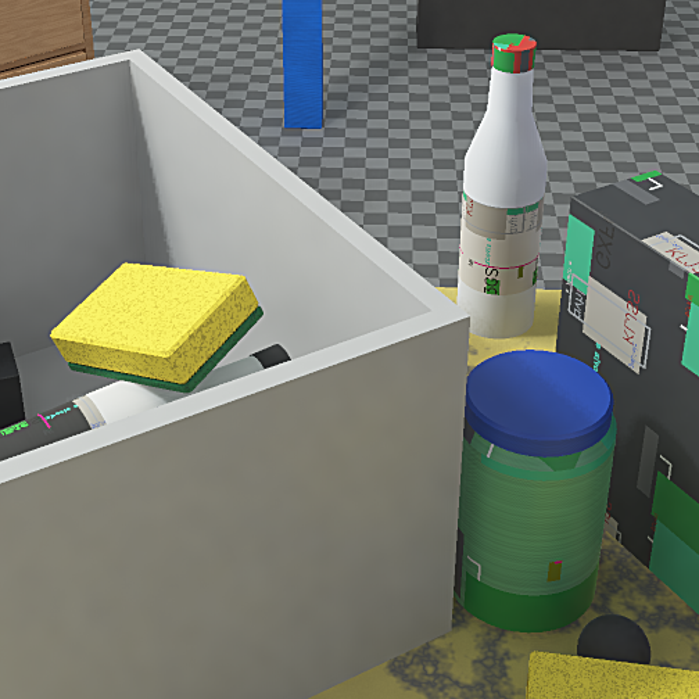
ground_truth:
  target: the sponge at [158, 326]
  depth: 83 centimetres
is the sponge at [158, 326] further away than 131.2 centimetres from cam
No.

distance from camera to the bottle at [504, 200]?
The depth is 110.6 centimetres.

